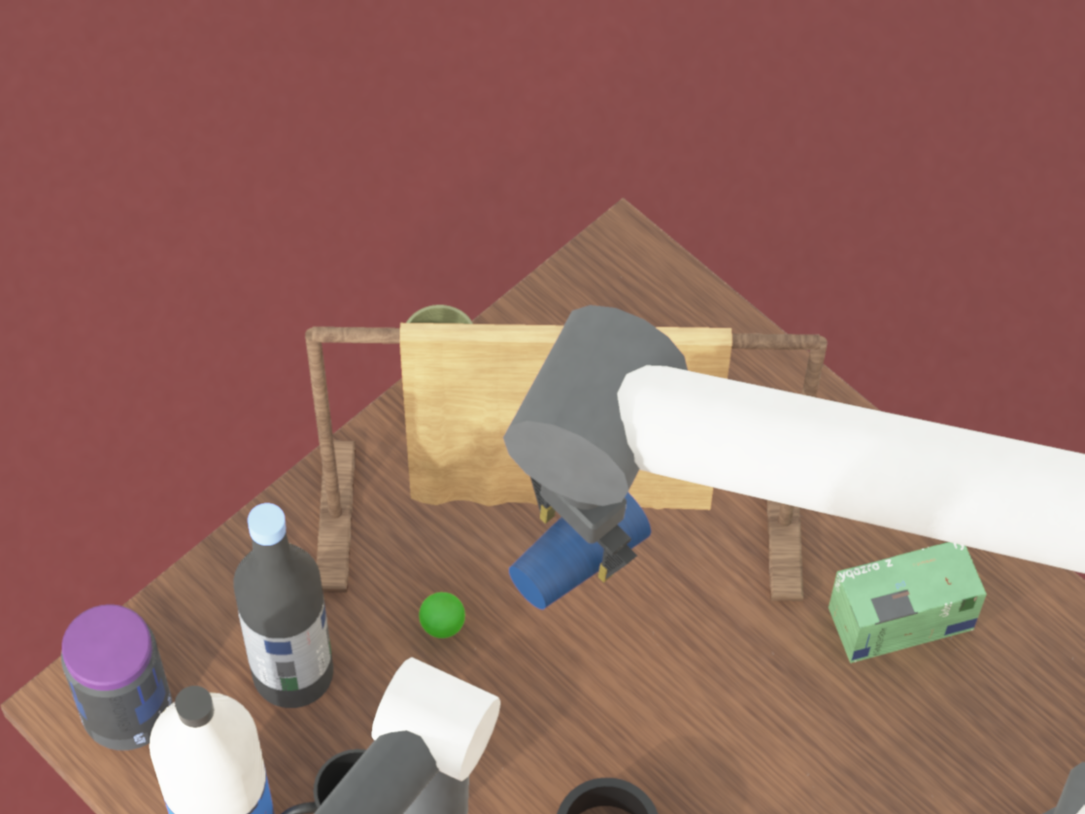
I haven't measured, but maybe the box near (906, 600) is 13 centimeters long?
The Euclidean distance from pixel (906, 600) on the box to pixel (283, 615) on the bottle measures 57 centimeters.
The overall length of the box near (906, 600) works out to 14 centimeters.
